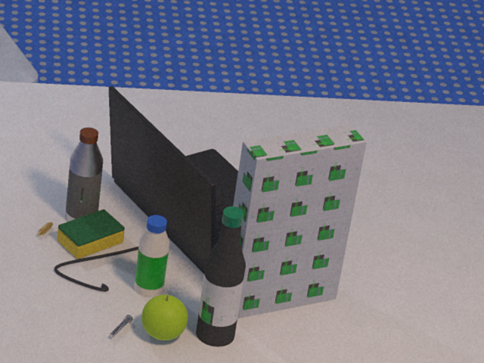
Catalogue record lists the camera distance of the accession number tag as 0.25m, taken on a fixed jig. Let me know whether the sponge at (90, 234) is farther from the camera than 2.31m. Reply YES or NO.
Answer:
YES.
